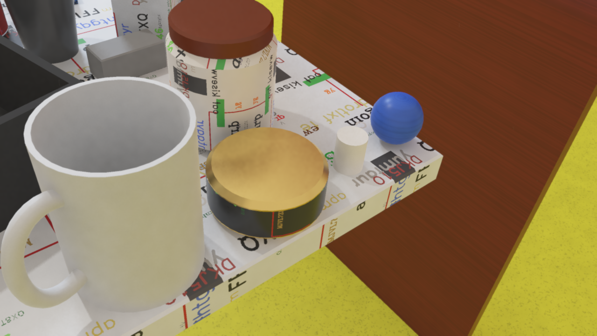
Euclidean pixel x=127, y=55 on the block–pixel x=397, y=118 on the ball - 24.2 centimeters.
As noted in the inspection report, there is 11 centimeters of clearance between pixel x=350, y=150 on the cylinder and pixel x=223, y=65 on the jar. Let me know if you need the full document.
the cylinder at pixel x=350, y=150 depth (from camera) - 40.3 centimeters.
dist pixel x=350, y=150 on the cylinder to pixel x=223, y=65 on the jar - 11 centimeters.
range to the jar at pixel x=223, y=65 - 37.3 centimeters.
